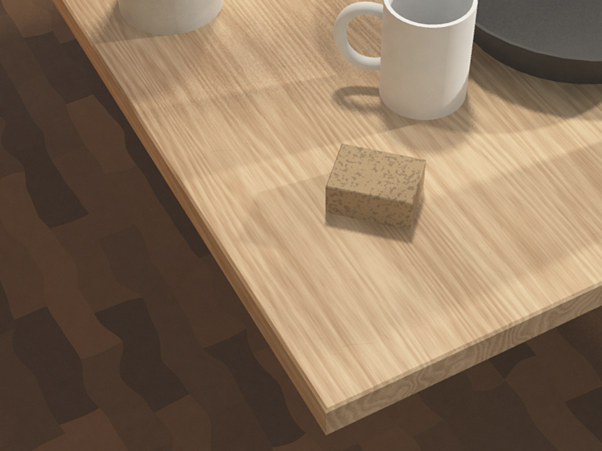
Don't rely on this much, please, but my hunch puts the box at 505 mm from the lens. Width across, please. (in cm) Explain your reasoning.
Distance ≈ 83.8 cm
Edge pixels: (329, 176), (420, 195)
Span in the image = √((420 - 329)² + (195 - 176)²) = 93 px
Focal length ≈ 1200 px
Physical span = distance · span in the image / focal length = 83.8 · 93 / 1200 = 6.5 cm
